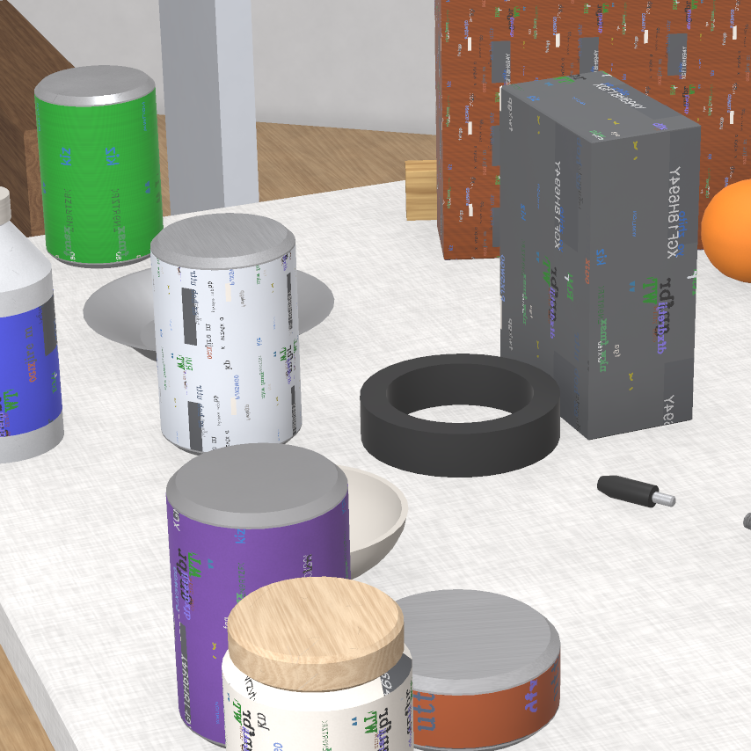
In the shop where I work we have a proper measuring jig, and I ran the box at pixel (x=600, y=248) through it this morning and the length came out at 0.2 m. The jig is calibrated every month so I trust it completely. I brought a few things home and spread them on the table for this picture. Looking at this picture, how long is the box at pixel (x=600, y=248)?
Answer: 0.2 m
